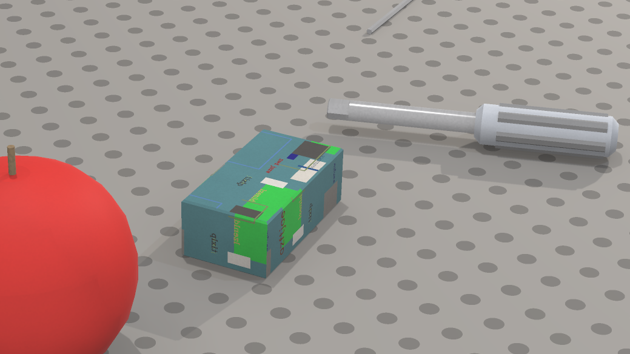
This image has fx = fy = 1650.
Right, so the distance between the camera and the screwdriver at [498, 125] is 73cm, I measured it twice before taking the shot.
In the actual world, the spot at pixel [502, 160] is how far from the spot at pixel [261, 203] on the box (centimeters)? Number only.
14
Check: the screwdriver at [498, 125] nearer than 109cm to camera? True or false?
true
